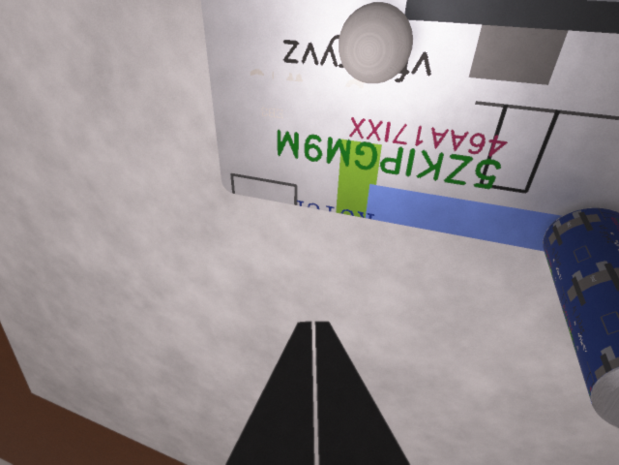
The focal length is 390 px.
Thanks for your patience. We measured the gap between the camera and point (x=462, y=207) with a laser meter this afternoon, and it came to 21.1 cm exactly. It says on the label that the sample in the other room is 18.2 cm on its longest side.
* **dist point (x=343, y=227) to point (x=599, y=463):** 26.7 cm
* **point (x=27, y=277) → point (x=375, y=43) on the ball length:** 41.2 cm
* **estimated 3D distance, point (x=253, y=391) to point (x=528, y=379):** 24.2 cm
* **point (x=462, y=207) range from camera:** 21.1 cm
